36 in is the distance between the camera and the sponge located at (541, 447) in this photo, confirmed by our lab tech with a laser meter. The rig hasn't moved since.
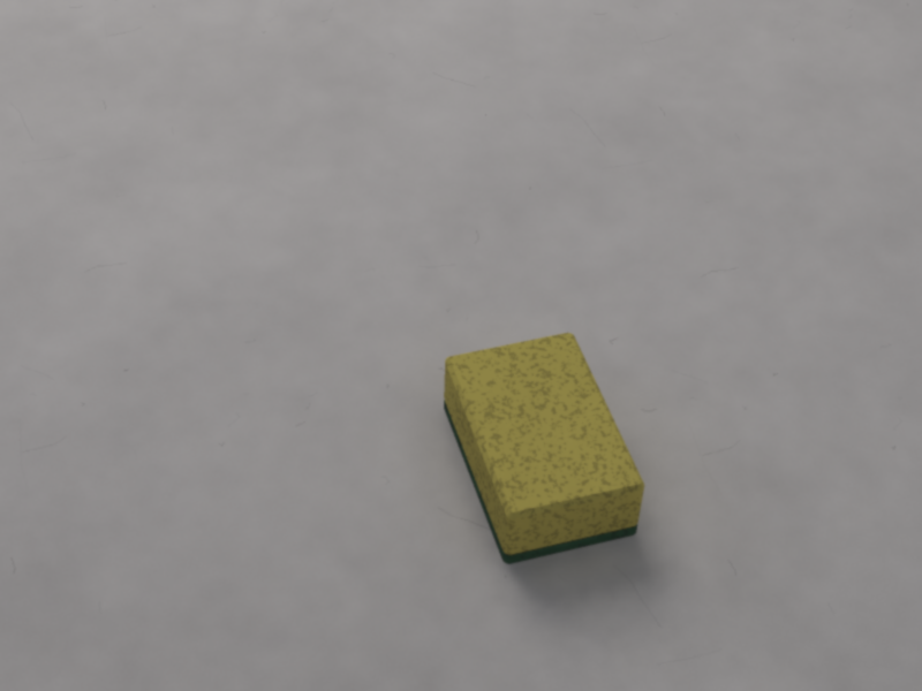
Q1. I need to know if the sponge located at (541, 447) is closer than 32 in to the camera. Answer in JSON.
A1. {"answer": false}

